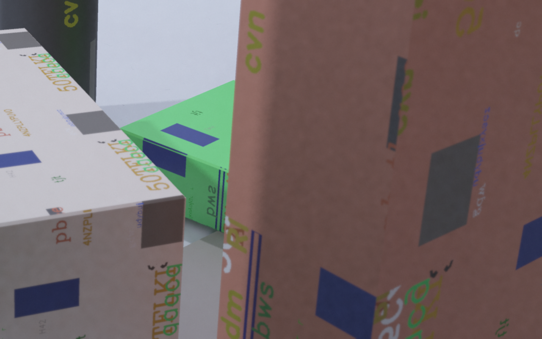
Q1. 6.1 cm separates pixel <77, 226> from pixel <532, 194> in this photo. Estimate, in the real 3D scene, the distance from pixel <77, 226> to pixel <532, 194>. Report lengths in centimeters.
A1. 6.1 cm

